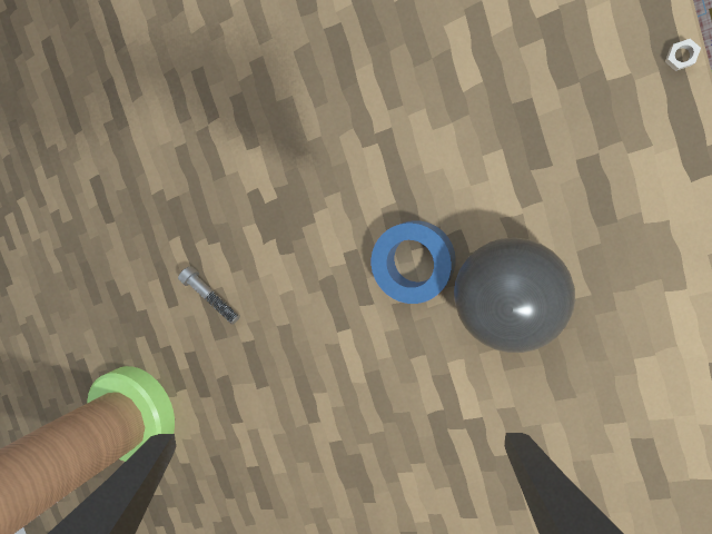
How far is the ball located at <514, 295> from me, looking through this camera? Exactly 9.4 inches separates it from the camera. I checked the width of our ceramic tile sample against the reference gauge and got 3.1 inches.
It's 9.4 inches, as stated.
